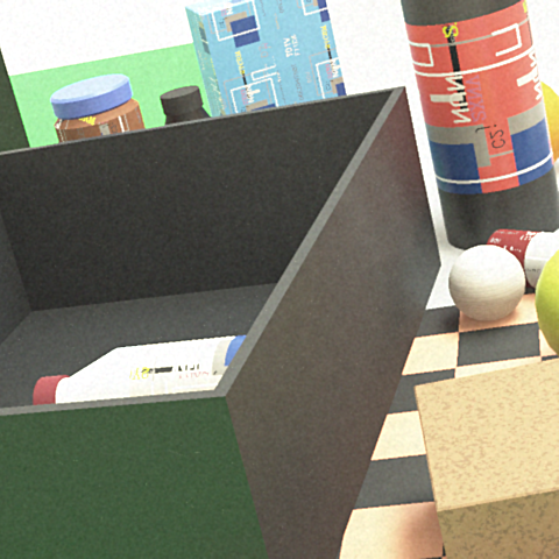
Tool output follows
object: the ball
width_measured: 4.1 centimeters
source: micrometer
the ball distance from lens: 76.5 centimeters.
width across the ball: 4.1 centimeters.
